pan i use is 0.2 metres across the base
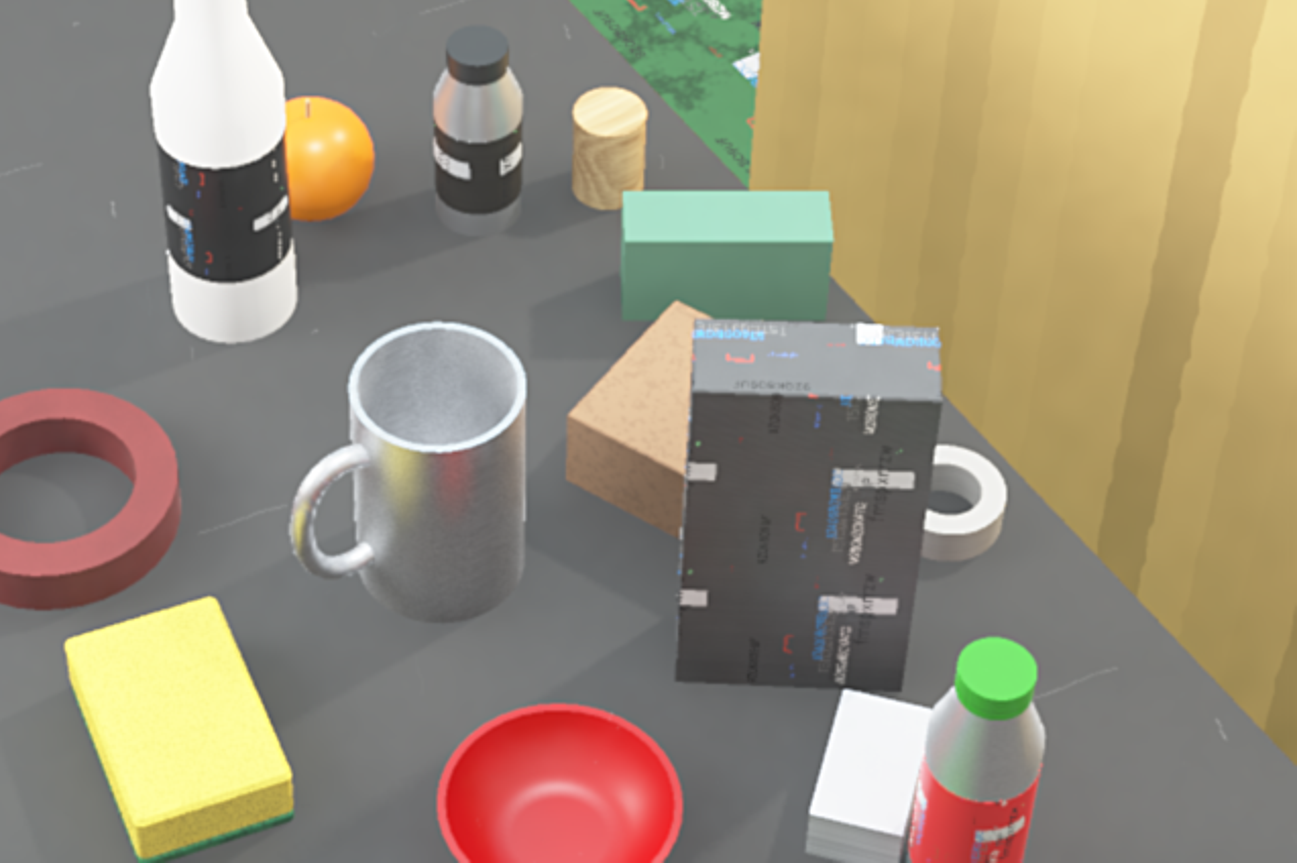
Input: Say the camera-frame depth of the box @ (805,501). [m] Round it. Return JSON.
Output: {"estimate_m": 1.3}
